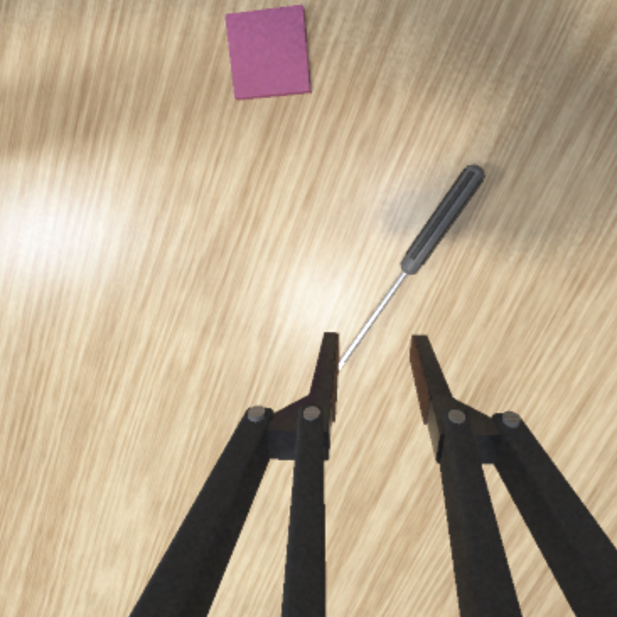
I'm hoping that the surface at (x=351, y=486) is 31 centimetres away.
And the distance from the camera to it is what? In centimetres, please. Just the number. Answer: 29.7
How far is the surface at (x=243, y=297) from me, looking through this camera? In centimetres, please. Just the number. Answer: 26.8
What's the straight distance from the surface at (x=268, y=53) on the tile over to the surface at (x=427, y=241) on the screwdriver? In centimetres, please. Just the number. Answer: 14.8
